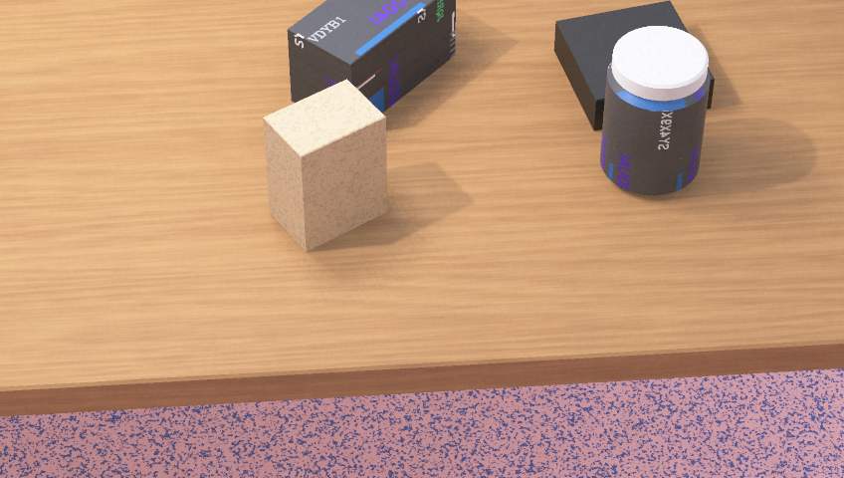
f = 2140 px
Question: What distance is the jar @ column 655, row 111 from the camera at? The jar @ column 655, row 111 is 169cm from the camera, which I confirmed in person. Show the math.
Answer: Depth = 169.0 cm (your figure)
So the depth is 169.0 cm.
